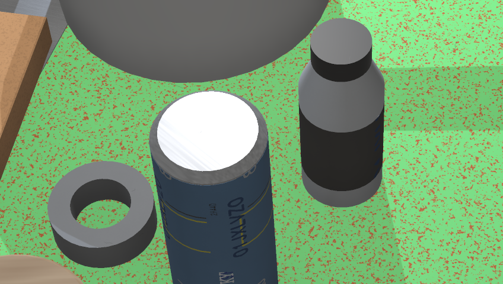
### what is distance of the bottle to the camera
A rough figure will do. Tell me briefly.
Maybe 75 centimeters.

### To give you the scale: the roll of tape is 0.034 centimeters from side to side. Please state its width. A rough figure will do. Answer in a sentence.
That 0.034 centimeters doesn't fit this picture. I'd estimate 5 centimeters.

